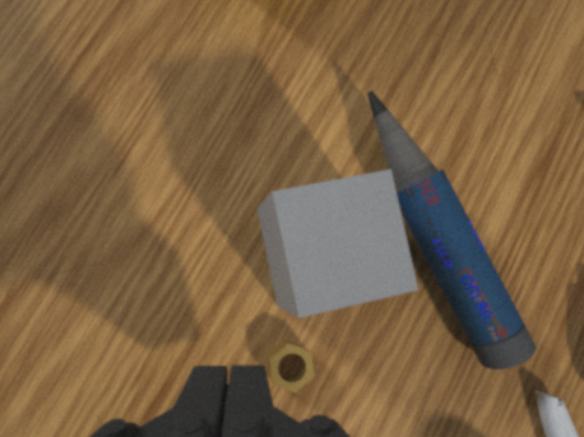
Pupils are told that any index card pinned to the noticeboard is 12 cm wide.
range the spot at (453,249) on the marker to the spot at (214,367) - 8 cm
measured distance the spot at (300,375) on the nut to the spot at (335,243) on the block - 5 cm
